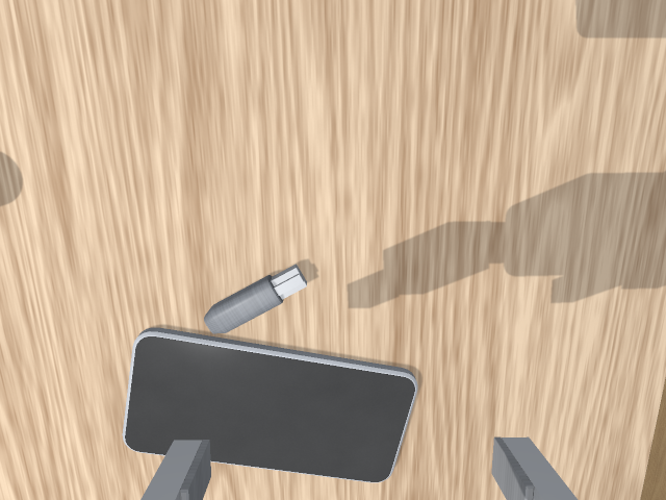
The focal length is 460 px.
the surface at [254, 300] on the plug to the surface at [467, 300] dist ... 12 centimeters
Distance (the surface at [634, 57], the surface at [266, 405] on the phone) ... 26 centimeters
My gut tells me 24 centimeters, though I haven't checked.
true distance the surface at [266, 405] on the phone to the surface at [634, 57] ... 26 centimeters
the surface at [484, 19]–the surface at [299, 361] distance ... 19 centimeters
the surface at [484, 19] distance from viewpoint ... 21 centimeters
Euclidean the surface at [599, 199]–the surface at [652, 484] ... 133 centimeters
